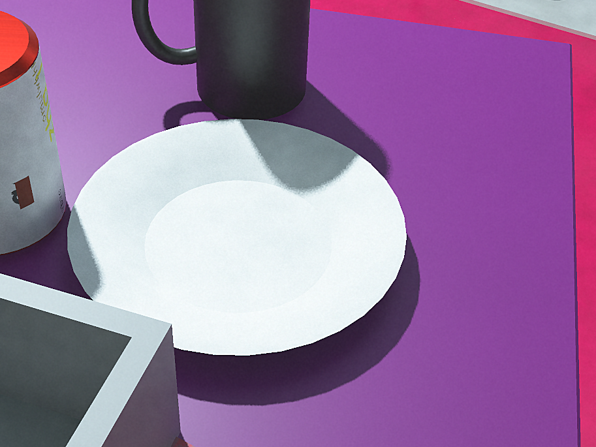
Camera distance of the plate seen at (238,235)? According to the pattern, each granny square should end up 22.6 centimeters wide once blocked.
52.6 centimeters
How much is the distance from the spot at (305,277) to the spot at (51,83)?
23.2 centimeters
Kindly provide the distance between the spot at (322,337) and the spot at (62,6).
35.8 centimeters
